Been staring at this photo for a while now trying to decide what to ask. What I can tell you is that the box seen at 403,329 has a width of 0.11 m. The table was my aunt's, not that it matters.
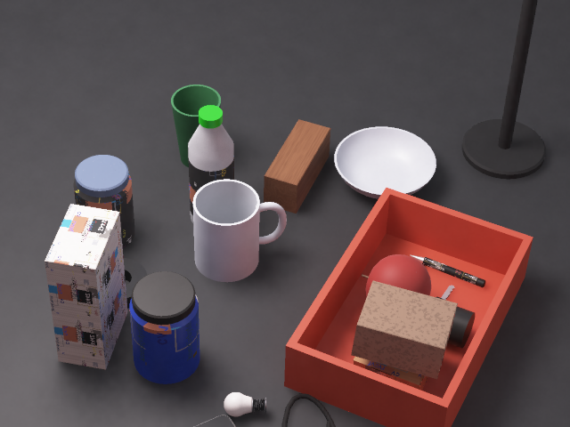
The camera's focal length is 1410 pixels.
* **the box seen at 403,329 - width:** 0.11 m
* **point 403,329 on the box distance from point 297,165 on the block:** 0.37 m
